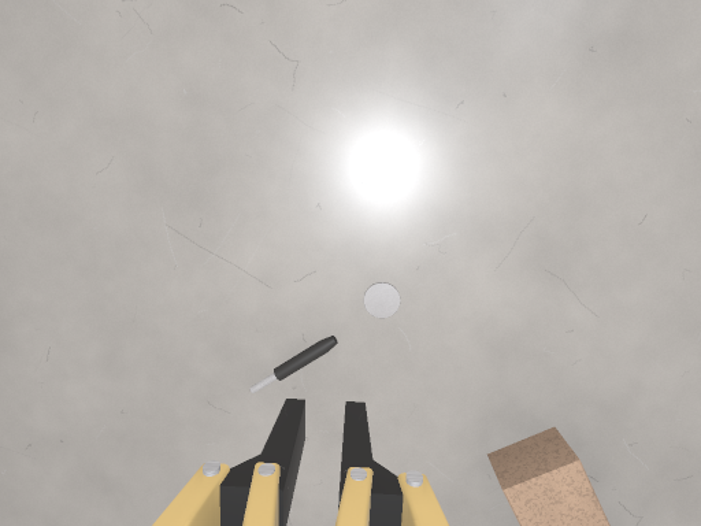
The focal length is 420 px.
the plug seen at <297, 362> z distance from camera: 227 mm.
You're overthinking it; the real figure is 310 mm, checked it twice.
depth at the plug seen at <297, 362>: 310 mm.
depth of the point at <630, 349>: 307 mm.
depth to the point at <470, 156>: 288 mm.
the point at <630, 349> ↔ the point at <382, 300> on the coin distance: 183 mm.
